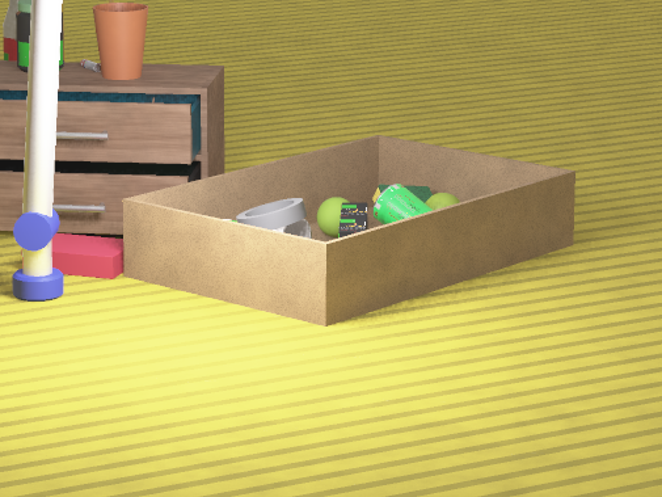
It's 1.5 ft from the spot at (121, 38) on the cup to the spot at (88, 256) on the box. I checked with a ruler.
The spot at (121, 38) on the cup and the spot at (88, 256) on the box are 1.5 ft apart.
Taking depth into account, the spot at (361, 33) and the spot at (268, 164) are 6.1 ft apart.
